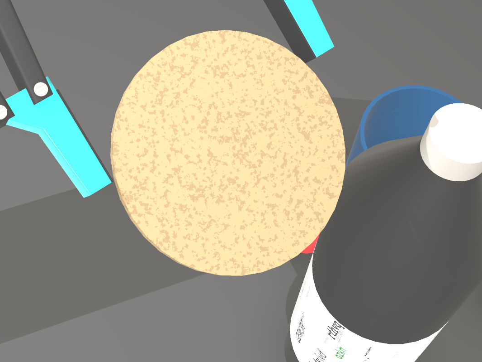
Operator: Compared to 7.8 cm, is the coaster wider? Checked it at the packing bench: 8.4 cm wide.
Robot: Yep.
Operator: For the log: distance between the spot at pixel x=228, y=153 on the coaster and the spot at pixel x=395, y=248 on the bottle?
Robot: Straight line: 13.5 cm.
